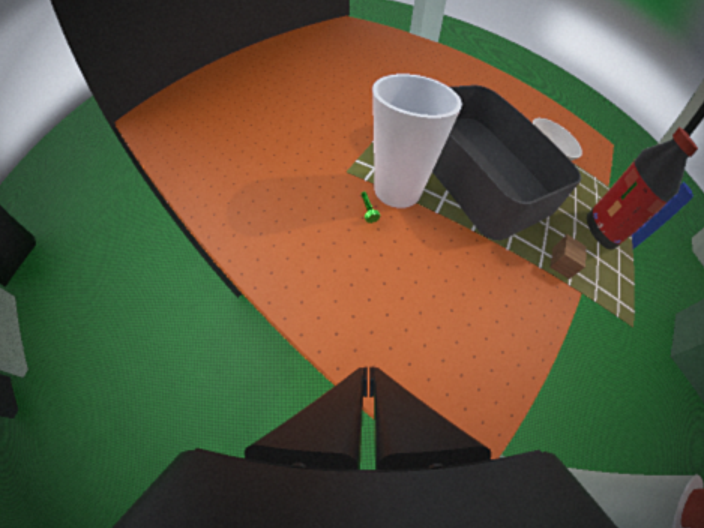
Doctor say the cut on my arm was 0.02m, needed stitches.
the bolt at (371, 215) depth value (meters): 0.26
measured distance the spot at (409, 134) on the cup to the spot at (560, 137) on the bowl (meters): 0.33
